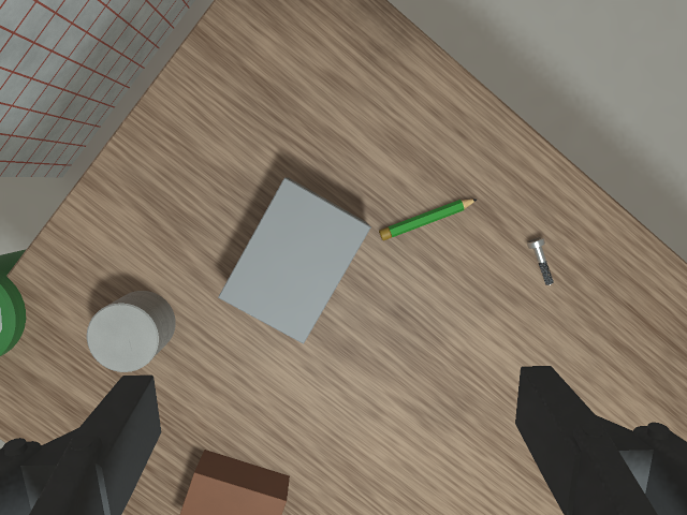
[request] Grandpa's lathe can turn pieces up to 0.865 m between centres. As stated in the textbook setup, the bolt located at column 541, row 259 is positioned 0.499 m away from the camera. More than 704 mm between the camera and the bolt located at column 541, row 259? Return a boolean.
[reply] false
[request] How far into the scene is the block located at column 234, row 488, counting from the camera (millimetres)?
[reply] 486 mm
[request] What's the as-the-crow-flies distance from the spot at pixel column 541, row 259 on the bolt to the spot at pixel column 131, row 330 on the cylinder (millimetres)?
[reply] 357 mm
